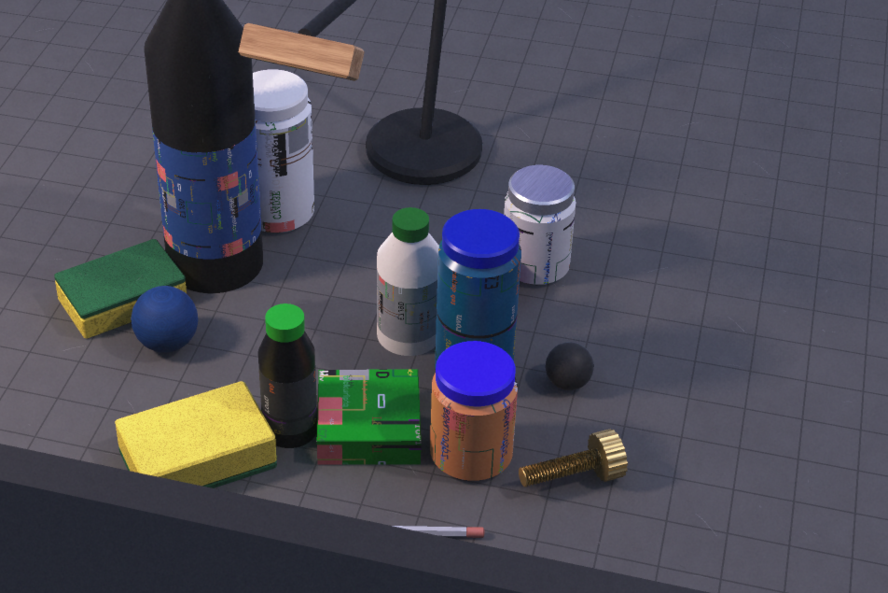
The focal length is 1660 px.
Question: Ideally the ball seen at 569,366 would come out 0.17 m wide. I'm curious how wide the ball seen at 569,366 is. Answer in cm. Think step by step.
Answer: Depth ≈ 135.8 cm
Endpoints: (553, 349), (586, 382)
Size in the image = √((586 − 553)² + (382 − 349)²) = 47 px
Actual size = depth × size in the image ÷ focal length = 135.8 × 47 ÷ 1660 = 3.8 cm
